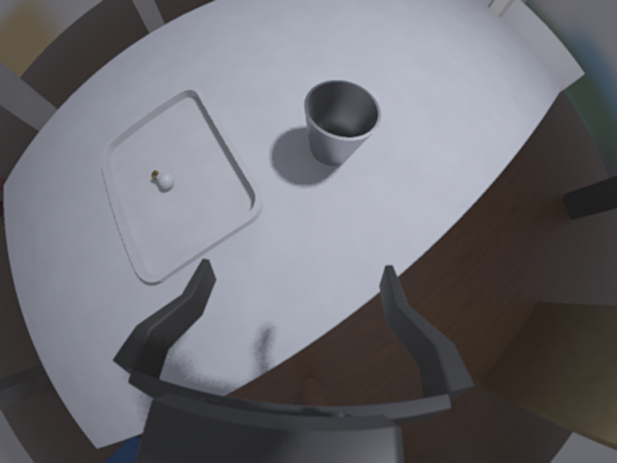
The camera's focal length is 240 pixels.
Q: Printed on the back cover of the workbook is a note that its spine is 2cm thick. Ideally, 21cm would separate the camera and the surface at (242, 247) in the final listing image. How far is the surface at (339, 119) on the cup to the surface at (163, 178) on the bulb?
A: 23.4cm
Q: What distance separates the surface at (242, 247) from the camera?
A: 27.7cm
